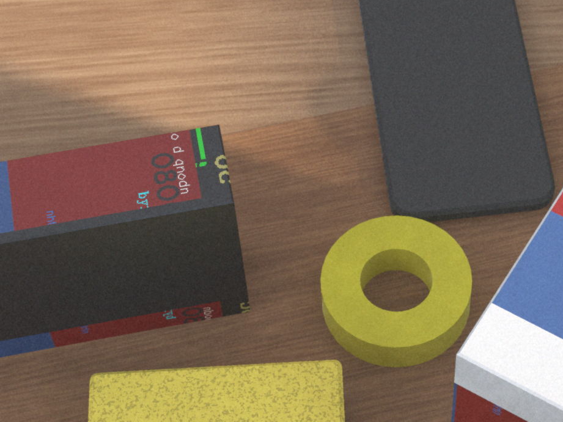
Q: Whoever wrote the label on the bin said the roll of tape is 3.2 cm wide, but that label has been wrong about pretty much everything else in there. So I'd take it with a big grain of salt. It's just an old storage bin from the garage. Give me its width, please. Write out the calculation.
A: Distance ≈ 71.9 cm
Edges: (321, 291), (471, 291)
Size in the image = 471 − 321 = 150 px
Focal length ≈ 1640 px
Physical size = distance × size in the image / focal length = 71.9 × 150 / 1640 = 6.6 cm
